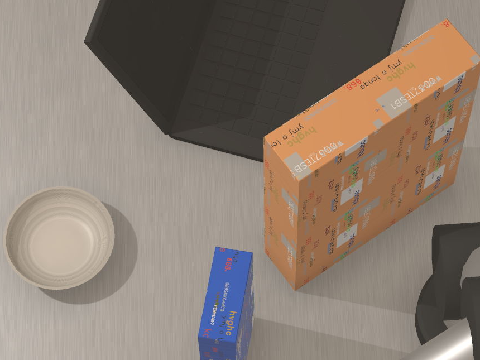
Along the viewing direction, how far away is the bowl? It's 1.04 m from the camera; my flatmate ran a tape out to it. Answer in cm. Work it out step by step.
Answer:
Depth = 104.0 cm (as stated)
No estimate is needed, so the answer is 104.0 cm.
